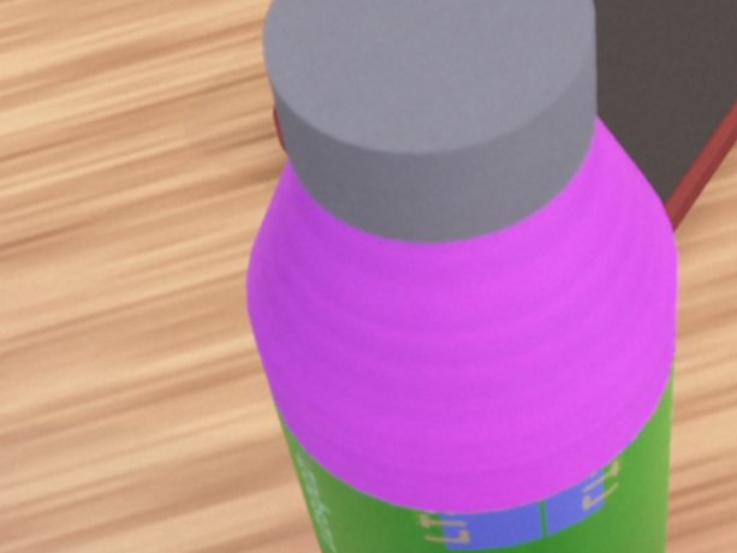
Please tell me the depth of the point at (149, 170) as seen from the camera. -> around 313 mm
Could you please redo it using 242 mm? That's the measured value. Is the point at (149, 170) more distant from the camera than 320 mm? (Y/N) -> N
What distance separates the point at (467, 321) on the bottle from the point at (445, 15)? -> around 22 mm
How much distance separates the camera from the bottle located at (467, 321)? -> around 128 mm
